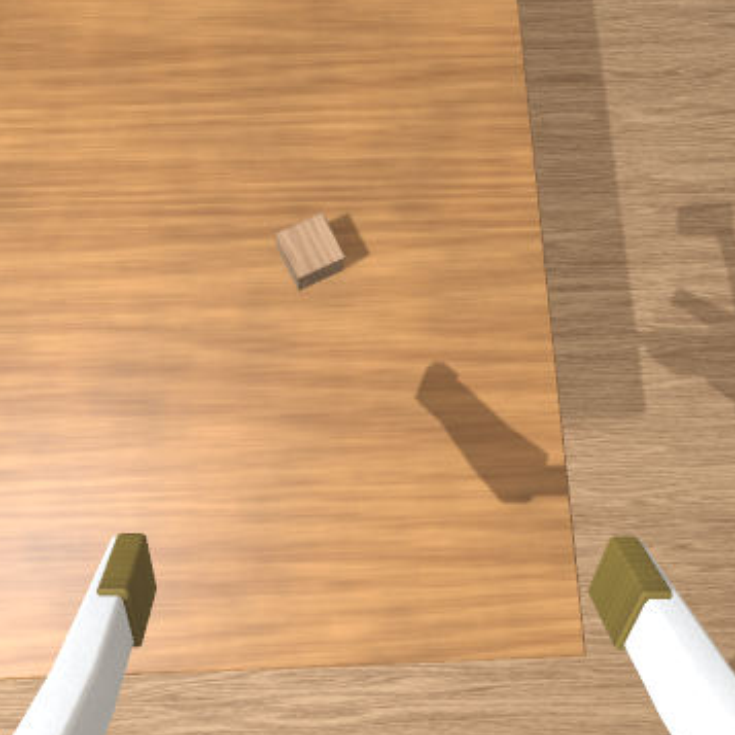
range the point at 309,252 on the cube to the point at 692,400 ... 101 cm
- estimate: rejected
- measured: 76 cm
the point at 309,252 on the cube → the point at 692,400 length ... 76 cm
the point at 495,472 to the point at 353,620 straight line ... 8.2 cm
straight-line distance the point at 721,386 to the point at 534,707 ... 49.6 cm
